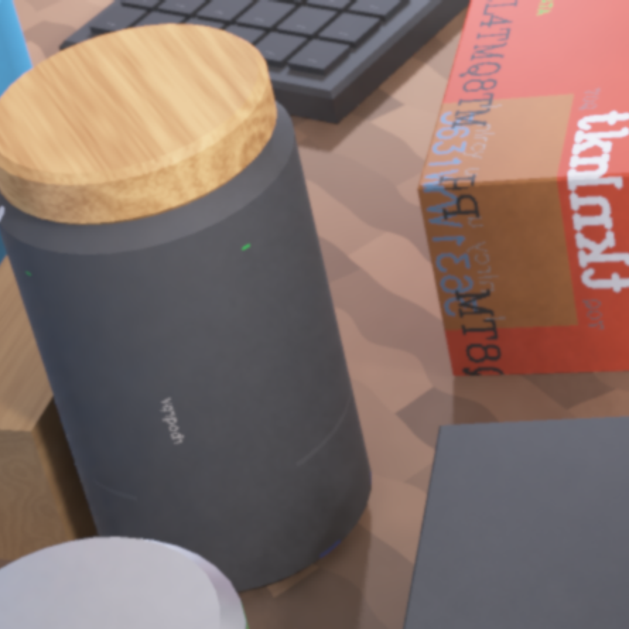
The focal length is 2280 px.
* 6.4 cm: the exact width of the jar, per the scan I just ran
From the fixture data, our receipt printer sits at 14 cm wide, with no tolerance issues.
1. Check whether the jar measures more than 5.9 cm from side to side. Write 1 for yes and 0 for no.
1
